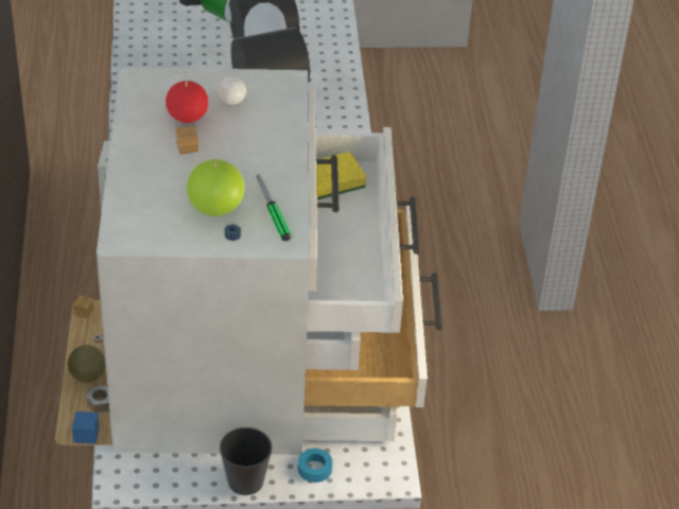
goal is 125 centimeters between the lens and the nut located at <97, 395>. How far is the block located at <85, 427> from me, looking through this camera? 260 centimeters
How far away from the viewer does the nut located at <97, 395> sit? 269 centimeters
